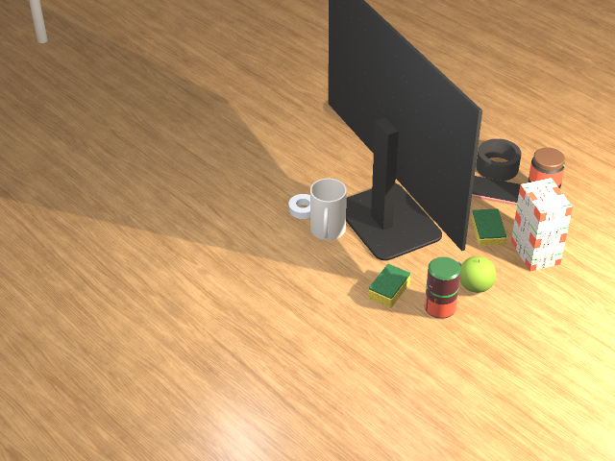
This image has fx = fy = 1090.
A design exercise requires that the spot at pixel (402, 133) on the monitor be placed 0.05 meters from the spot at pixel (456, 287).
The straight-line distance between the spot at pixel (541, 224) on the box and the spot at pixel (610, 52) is 0.92 meters.
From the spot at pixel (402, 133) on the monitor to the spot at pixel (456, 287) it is 0.34 meters.
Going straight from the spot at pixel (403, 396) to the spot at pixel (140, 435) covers 0.51 meters.
